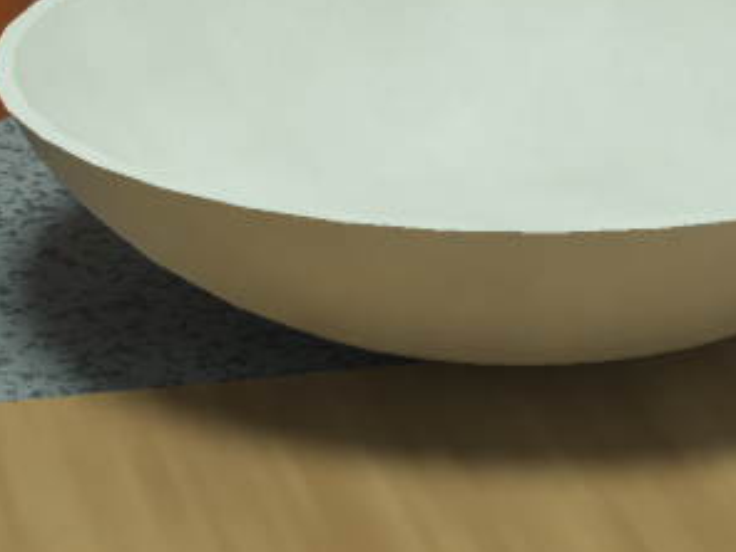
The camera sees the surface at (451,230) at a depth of 40.9 centimetres.
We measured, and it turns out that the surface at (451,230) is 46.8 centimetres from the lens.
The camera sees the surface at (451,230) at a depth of 46.8 centimetres.
